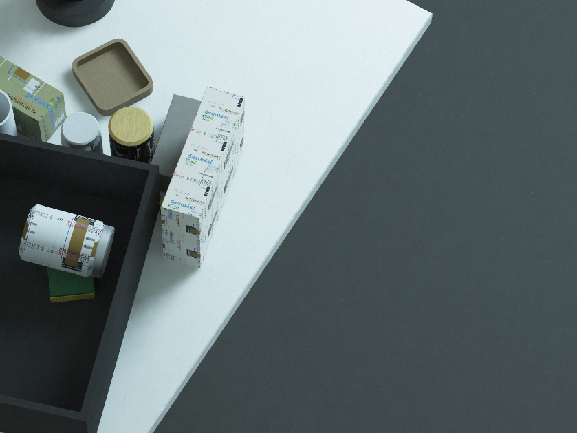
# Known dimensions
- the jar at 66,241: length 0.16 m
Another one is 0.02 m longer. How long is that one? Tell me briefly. Going by the figure you gave, it's 0.18 m.
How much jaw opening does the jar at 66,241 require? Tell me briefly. 0.1 m wide.
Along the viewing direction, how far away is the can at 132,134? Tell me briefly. Depth: 3.49 m.
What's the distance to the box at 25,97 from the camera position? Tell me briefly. That's 3.6 m.
